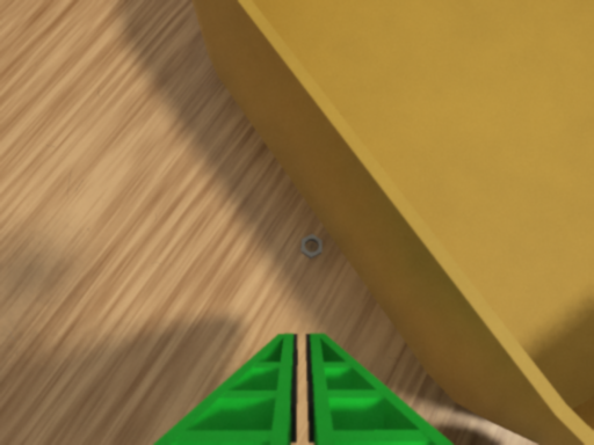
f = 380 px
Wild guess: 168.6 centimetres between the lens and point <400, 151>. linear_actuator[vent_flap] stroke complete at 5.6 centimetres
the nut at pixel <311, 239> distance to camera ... 18.1 centimetres
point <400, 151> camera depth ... 19.5 centimetres
